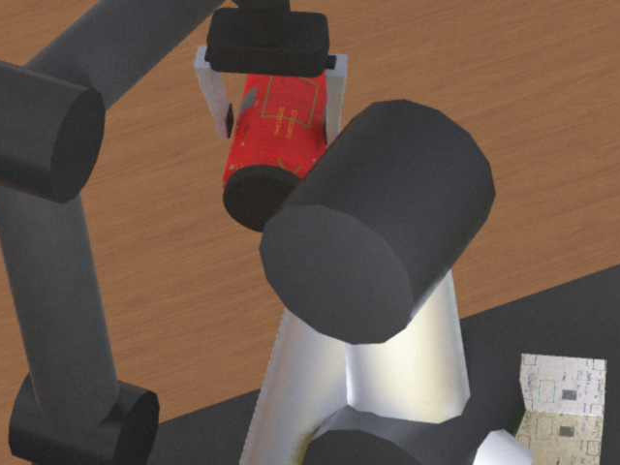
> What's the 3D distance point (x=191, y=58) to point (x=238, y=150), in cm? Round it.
136 centimeters
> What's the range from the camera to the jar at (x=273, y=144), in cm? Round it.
275 centimeters
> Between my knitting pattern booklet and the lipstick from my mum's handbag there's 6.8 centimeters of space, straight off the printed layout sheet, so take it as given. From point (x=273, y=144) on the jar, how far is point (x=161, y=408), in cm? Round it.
92 centimeters
